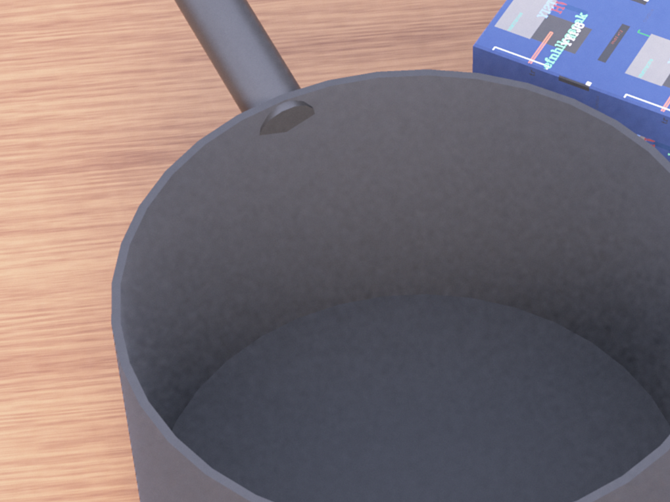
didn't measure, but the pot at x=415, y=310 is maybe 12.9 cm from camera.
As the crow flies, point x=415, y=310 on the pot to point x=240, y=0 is 13.8 cm.
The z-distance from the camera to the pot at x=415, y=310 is 108.4 cm.
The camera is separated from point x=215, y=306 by 104.5 cm.
